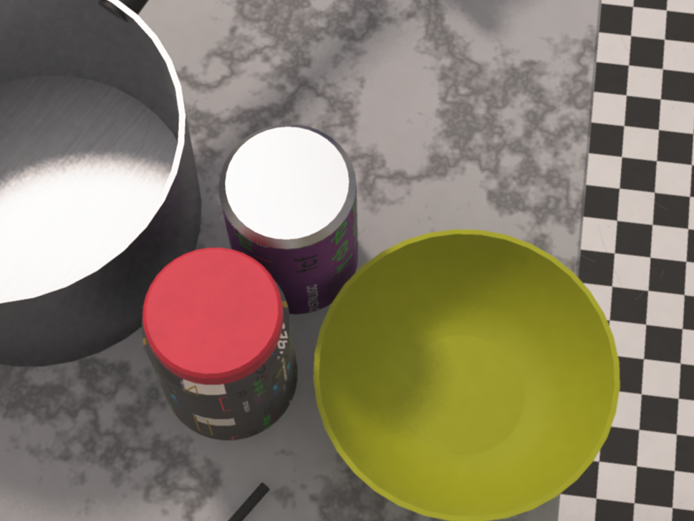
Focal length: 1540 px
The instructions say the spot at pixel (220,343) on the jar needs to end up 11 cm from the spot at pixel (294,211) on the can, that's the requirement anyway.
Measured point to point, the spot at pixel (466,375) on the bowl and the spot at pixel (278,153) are 17.5 cm apart.
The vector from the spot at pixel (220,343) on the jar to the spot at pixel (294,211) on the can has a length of 8.4 cm.
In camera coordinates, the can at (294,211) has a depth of 82.1 cm.
